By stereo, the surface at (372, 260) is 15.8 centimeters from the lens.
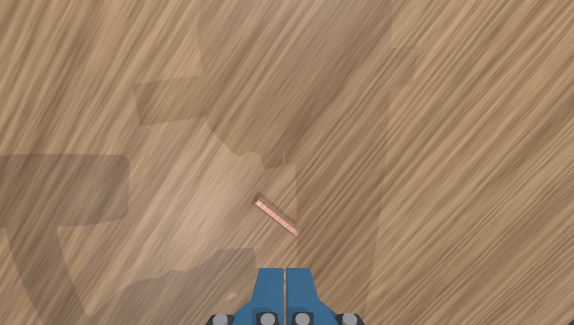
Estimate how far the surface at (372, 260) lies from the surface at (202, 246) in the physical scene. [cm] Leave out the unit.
8.4

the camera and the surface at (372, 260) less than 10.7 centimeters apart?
No

